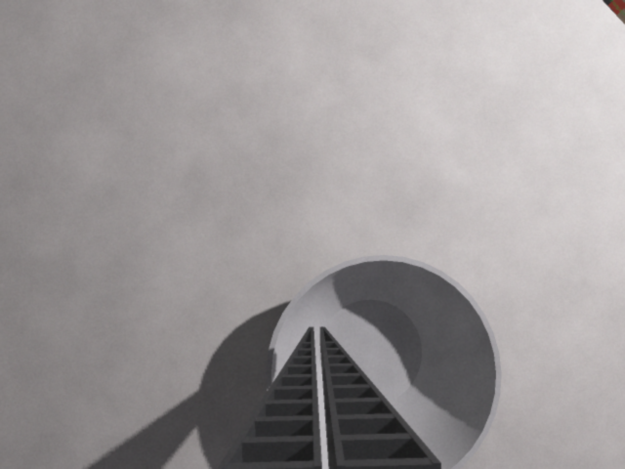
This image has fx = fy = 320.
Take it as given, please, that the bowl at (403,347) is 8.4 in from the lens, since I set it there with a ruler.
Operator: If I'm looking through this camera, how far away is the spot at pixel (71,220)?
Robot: about 8.6 in
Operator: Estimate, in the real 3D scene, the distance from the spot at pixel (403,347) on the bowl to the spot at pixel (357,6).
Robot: about 9.5 in
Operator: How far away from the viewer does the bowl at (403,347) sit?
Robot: 8.4 in
